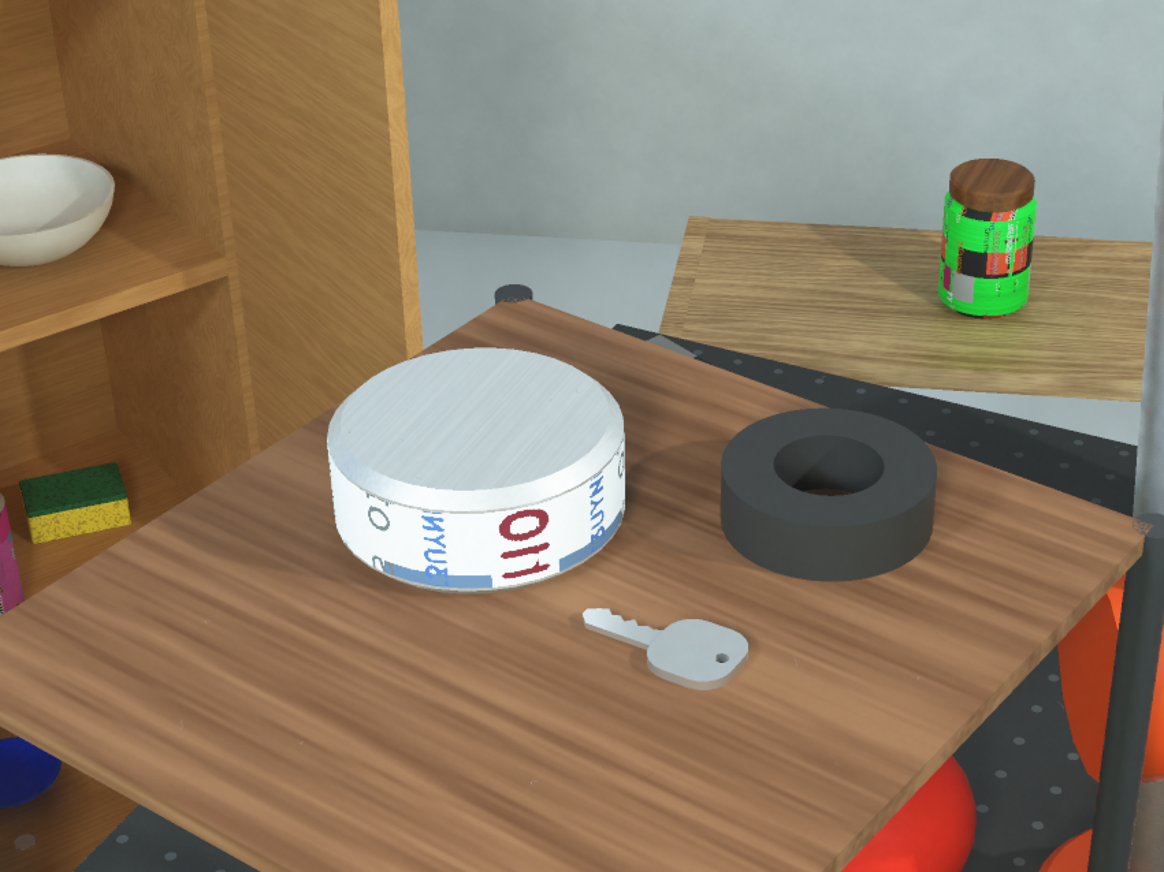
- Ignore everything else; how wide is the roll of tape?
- 61 mm
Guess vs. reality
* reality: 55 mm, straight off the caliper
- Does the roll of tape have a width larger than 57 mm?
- No
